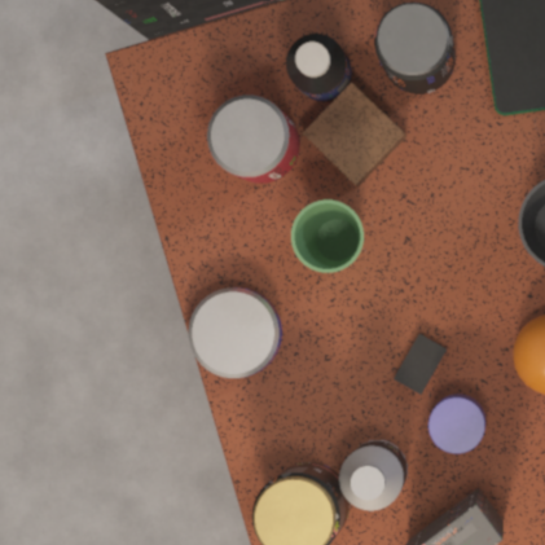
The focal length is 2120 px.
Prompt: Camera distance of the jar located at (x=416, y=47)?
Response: It's about 1.87 metres away.

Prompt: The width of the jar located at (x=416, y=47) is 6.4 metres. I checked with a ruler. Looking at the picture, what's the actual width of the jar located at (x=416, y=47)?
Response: That 6.4 metres doesn't fit this picture. I'd estimate 0.07 metres.

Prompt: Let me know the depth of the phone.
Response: About 2.01 metres.

